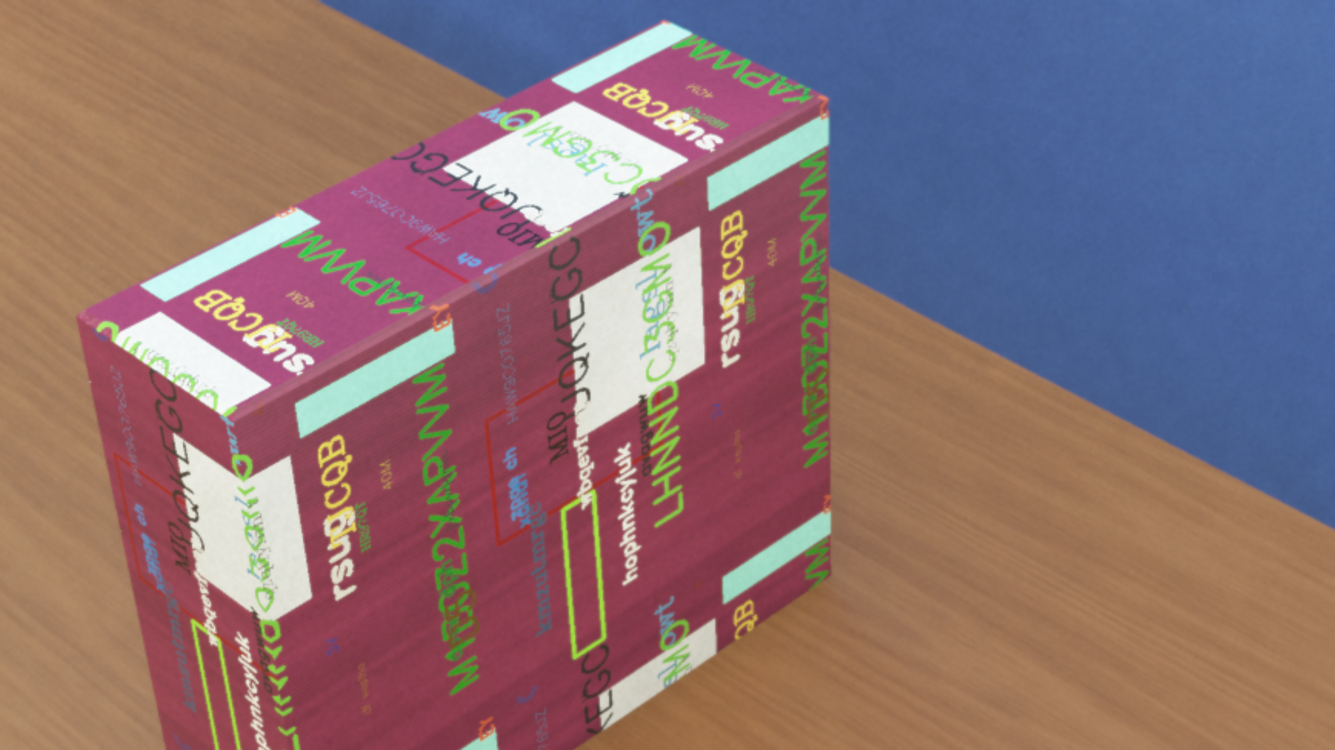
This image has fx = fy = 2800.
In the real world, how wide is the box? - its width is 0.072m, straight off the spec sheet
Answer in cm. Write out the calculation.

Physical span ≈ 7.2 cm (your figure)
So the width is 7.2 cm.
